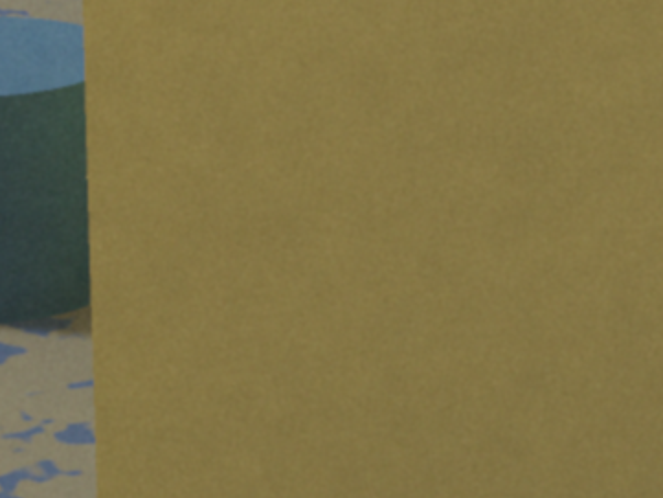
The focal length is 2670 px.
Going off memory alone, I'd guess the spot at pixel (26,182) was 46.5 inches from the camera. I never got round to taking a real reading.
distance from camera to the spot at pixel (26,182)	11.4 inches
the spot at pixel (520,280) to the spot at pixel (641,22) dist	0.7 inches
